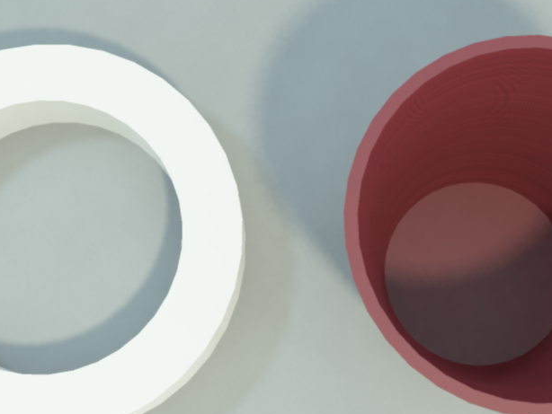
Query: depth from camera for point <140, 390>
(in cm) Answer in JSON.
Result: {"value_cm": 31.5}
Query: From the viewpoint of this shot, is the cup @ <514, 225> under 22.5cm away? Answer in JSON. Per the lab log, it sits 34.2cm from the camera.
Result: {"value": false}
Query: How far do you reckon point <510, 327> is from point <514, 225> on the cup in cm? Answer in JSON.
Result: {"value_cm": 3}
